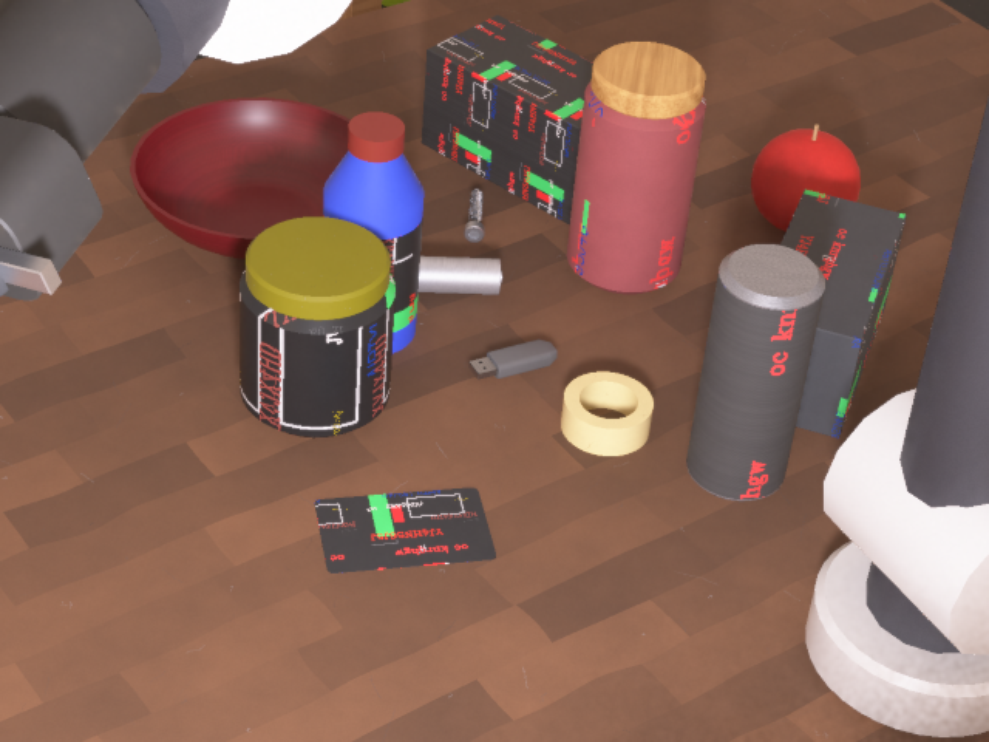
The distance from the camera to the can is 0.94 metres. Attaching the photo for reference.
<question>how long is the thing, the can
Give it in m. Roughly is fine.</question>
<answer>It's 0.13 metres long.</answer>
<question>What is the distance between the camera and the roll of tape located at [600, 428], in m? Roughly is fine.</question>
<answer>The depth is 1 metre.</answer>
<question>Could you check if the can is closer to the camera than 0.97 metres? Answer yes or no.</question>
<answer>yes</answer>
